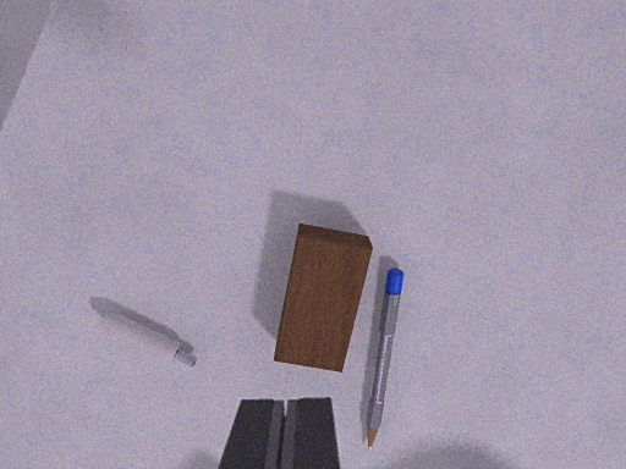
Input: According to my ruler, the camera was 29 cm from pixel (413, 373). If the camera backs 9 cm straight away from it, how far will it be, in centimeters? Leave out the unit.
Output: 38
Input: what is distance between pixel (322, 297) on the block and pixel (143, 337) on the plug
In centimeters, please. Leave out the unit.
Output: 11.5
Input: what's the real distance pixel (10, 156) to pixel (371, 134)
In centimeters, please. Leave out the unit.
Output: 20.6
